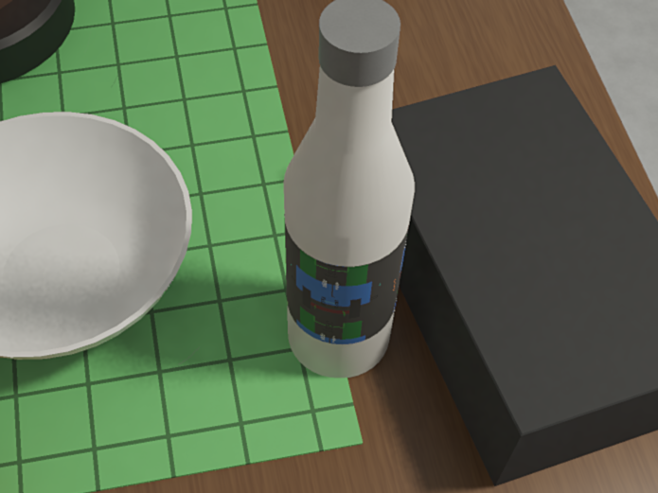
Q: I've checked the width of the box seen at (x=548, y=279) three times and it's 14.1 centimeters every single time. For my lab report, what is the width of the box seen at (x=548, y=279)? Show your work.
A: Actual size = 14.1 cm (given)
There's nothing to calculate: the width is 14.1 cm.
